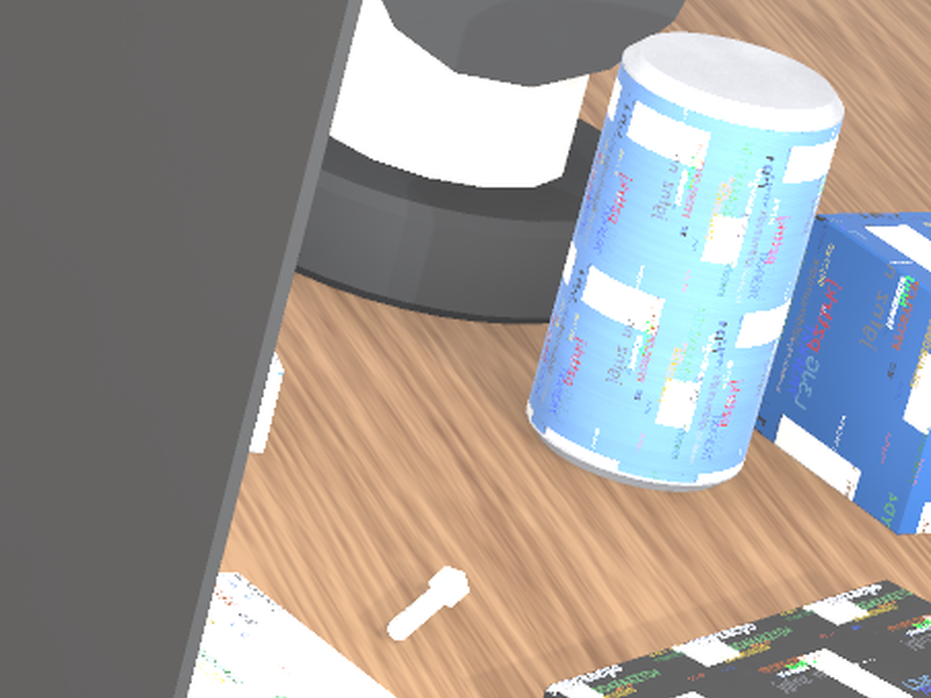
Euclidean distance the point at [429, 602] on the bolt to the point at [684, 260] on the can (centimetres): 16
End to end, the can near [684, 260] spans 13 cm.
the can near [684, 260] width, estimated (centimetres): 6
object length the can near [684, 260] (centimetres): 13
